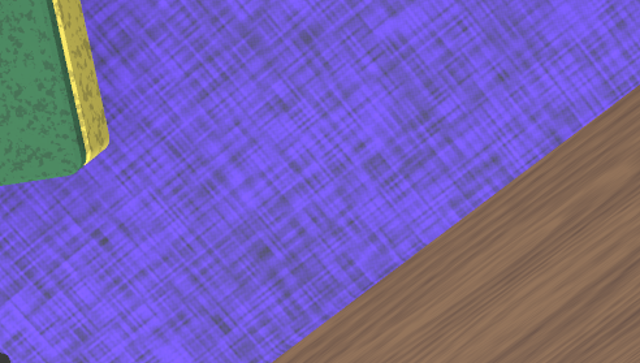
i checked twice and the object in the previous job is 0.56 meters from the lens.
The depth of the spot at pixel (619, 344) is 0.885 meters.
